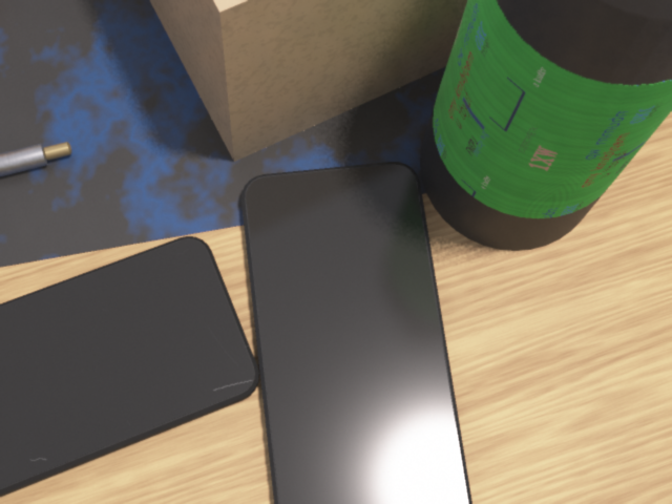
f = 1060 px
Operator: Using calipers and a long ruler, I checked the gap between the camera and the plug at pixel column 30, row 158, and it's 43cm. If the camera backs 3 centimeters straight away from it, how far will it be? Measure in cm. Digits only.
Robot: 46
